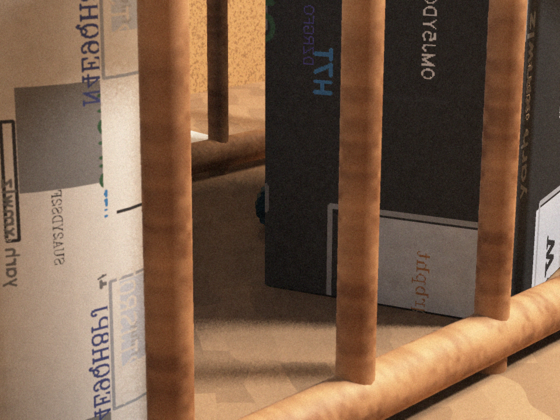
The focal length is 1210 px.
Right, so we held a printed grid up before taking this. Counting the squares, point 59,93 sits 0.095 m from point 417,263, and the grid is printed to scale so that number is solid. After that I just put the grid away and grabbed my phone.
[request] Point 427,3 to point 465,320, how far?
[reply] approximately 0.055 m
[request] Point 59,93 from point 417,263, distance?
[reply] 0.095 m
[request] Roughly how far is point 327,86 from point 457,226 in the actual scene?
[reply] approximately 0.034 m
